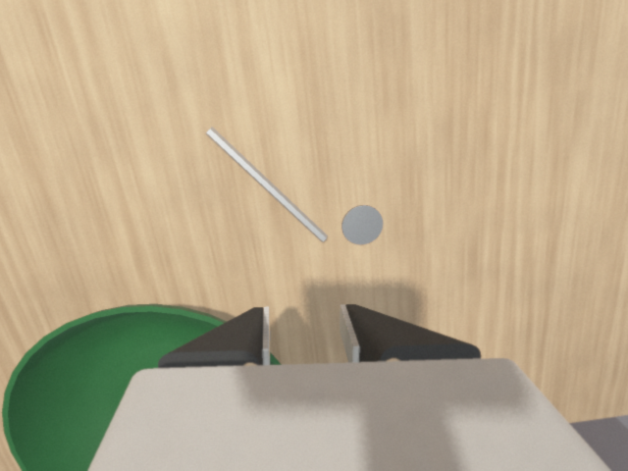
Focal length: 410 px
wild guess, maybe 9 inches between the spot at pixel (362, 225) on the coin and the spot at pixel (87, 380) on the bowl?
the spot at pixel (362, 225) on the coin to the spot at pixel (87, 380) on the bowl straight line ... 7 inches
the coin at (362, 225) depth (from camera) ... 9 inches
